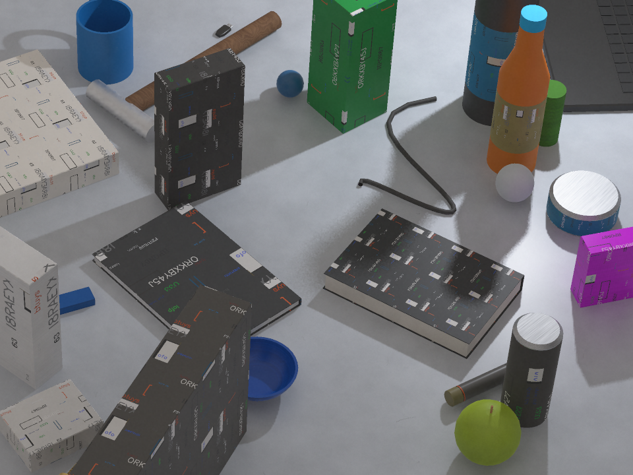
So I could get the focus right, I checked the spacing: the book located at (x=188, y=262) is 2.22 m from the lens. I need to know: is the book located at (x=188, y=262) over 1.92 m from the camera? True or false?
true
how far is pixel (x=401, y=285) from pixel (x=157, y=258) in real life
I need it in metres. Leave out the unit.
0.25
